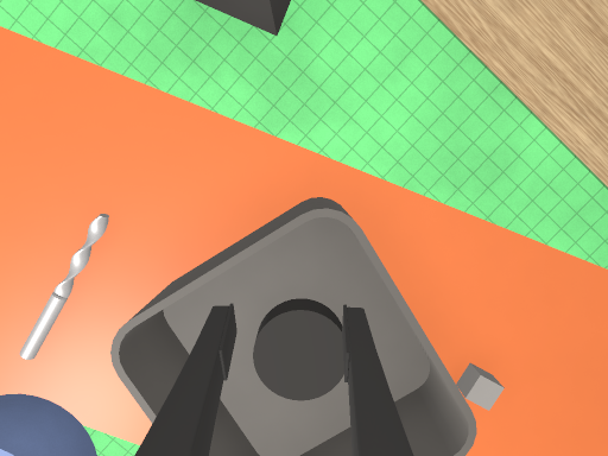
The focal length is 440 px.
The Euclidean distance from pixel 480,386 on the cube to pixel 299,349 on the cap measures 11.2 cm.
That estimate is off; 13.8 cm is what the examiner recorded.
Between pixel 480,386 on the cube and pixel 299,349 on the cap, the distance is 13.8 cm.
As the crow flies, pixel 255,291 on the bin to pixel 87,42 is 21.6 cm.
